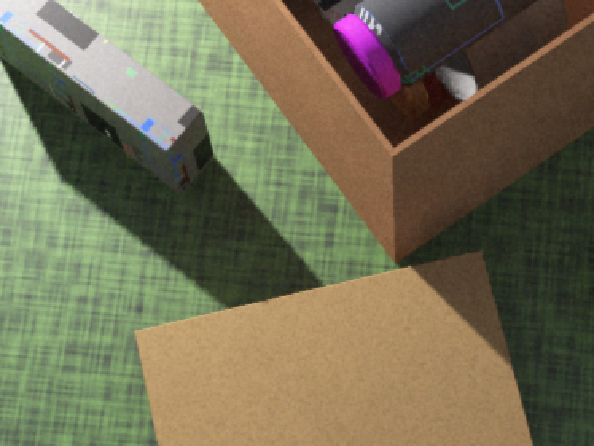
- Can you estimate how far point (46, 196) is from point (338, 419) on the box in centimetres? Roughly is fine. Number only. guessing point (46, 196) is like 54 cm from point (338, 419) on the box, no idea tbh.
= 27
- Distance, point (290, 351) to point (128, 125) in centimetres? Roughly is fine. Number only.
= 19
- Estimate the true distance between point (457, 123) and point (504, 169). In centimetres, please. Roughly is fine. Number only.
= 16
